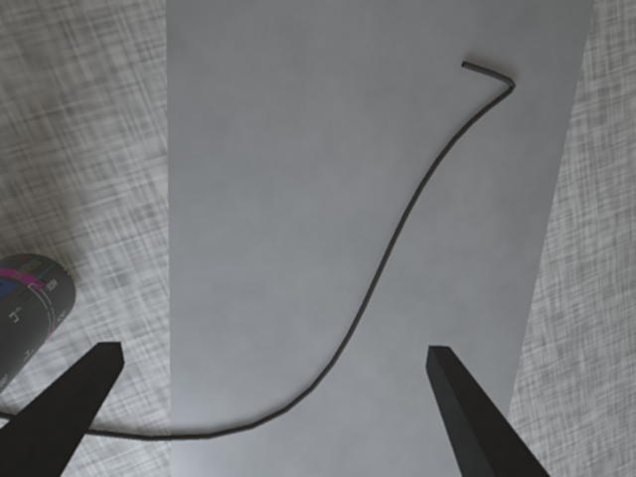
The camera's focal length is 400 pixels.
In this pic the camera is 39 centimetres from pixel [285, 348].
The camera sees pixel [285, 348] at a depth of 39 centimetres.
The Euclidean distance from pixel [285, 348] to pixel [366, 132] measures 22 centimetres.
